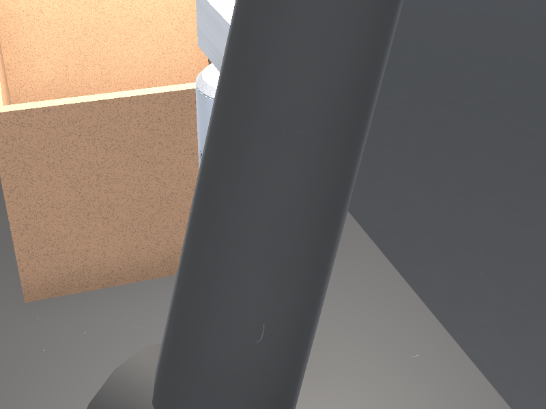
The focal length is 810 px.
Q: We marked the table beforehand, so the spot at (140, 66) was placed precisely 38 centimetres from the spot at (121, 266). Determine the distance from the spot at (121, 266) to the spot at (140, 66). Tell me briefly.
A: A string stretched from the spot at (121, 266) to the spot at (140, 66) would measure 38 centimetres.
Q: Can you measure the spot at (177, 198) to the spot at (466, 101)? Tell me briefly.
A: A string stretched from the spot at (177, 198) to the spot at (466, 101) would measure 272 centimetres.
